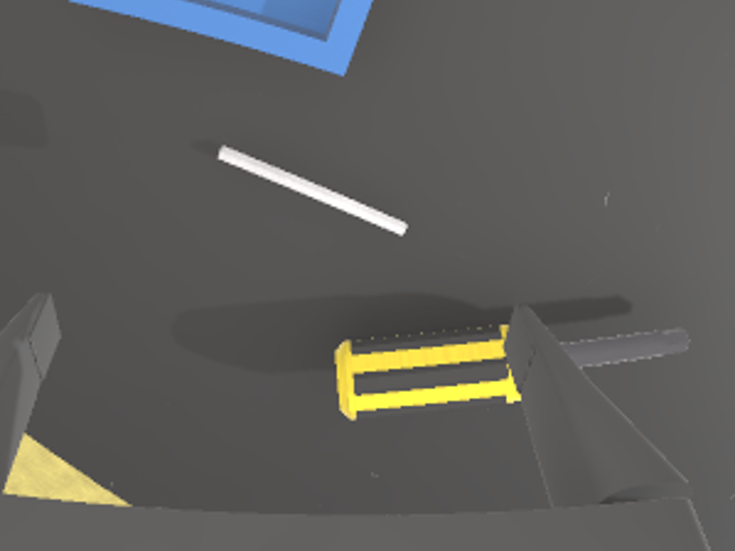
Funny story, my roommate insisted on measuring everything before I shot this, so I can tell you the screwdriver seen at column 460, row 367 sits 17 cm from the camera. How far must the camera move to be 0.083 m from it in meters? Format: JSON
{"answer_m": 0.087}
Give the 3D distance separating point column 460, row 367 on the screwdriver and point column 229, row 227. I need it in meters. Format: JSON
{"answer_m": 0.069}
